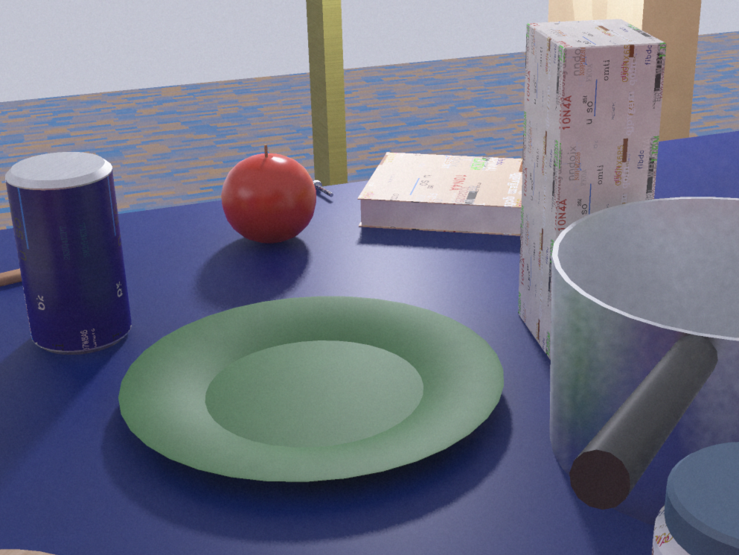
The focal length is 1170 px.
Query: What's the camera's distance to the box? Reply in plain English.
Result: Roughly 28.1 inches from the viewpoint.
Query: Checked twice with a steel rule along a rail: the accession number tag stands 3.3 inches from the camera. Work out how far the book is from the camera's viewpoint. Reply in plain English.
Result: Depth: 39 inches.
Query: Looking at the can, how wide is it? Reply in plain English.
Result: I'd say 2.5 inches.
